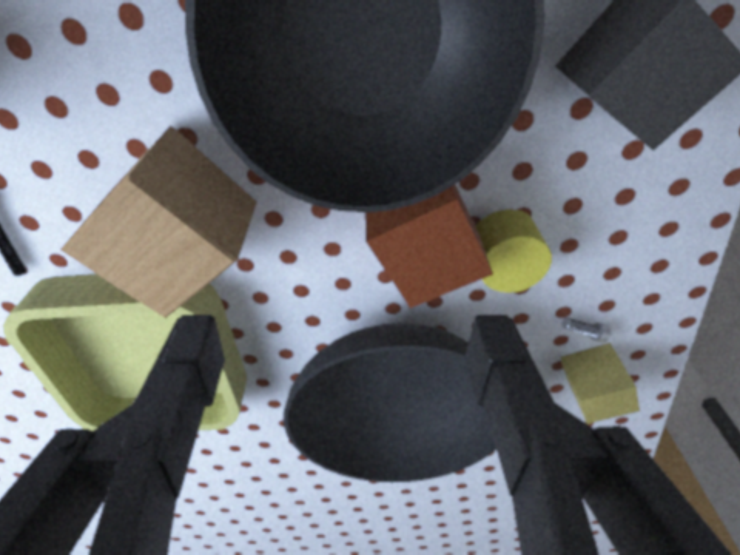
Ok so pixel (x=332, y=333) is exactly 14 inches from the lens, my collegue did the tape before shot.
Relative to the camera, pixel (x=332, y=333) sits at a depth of 14 inches.
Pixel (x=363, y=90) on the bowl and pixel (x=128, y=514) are 8.3 inches apart.
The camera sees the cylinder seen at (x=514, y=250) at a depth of 10.7 inches.
